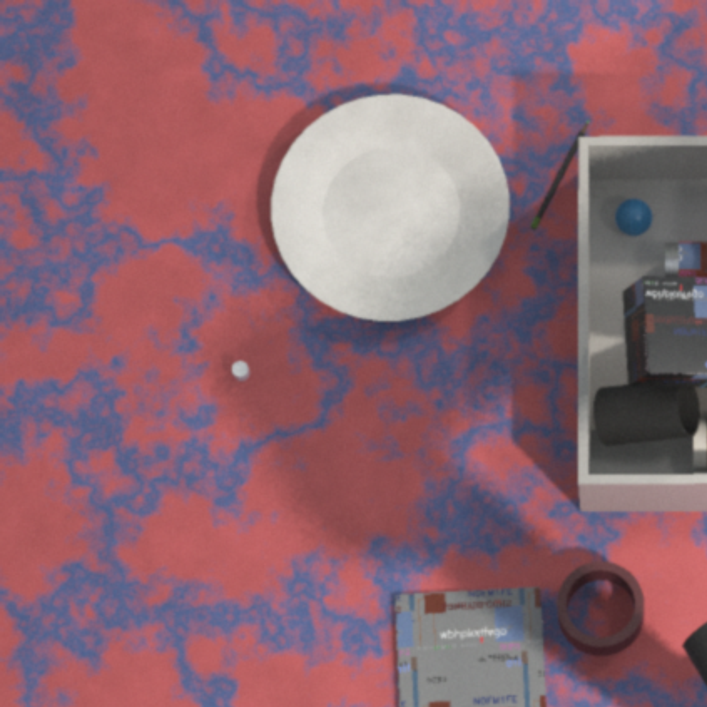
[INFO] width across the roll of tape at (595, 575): 0.1 metres
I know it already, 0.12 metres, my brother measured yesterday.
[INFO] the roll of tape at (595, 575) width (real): 0.12 metres
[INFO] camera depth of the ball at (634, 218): 6.14 metres
